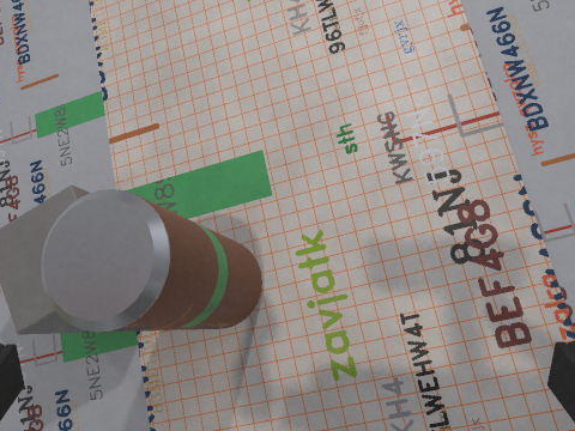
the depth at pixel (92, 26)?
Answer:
38 centimeters
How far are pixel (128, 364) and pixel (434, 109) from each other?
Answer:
24 centimeters
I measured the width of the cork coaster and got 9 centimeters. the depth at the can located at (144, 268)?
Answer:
19 centimeters
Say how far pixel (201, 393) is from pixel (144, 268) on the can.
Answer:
15 centimeters
